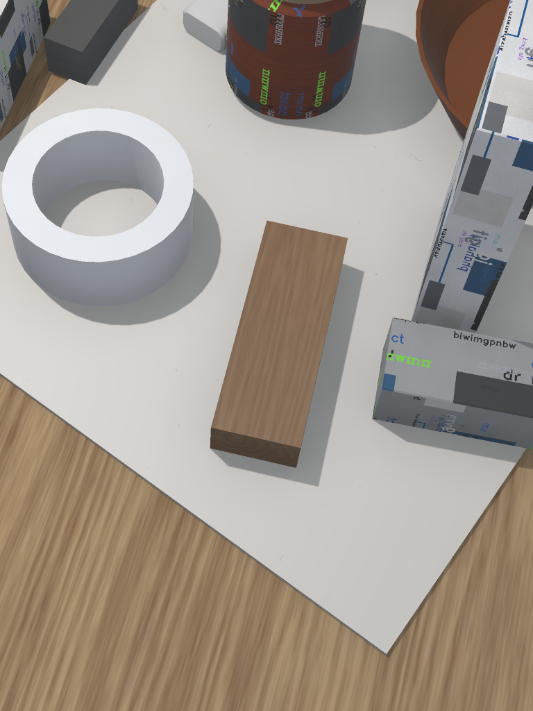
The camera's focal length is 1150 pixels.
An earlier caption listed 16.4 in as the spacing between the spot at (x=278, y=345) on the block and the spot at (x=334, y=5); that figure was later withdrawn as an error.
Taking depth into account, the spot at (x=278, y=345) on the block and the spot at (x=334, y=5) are 8 in apart.
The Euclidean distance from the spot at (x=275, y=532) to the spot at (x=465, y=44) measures 14.9 in.
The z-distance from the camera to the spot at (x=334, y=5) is 26.6 in.
